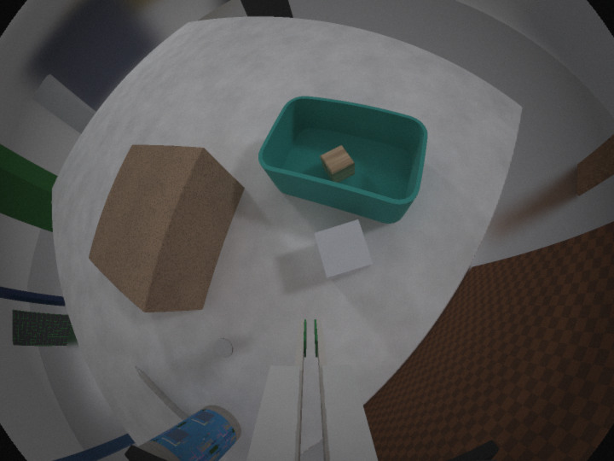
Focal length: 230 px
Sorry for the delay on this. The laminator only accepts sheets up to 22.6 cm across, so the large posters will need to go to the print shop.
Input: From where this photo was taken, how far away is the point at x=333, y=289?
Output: About 22.2 cm.
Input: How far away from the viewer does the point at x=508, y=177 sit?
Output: About 94.4 cm.
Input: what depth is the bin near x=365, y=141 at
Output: About 25.5 cm.
